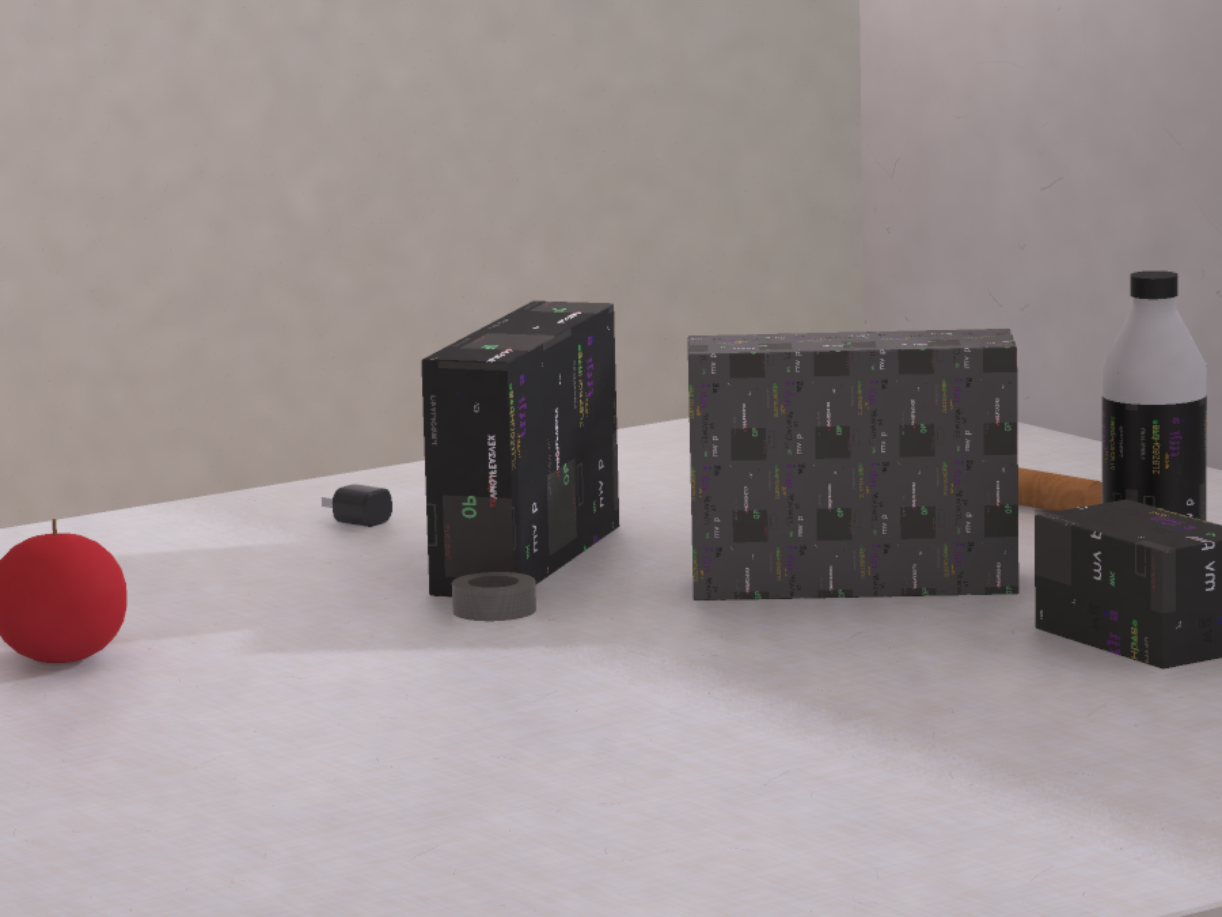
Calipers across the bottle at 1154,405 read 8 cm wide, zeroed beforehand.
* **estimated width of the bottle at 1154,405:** 8 cm
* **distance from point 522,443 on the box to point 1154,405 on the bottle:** 49 cm
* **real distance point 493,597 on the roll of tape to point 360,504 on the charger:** 35 cm
